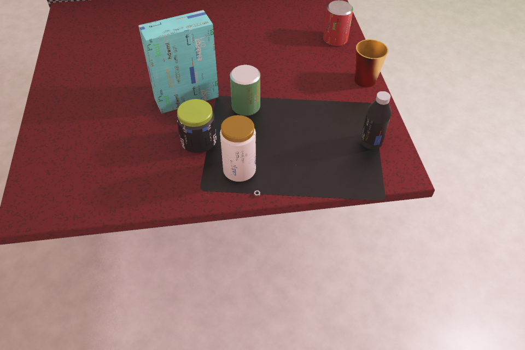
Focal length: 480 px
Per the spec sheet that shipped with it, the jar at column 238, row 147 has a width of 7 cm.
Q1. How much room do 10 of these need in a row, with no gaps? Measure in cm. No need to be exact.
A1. 70 cm

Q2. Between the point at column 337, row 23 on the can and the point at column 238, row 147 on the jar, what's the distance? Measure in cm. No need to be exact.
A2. 56 cm

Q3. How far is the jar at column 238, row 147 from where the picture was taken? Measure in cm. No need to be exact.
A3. 97 cm

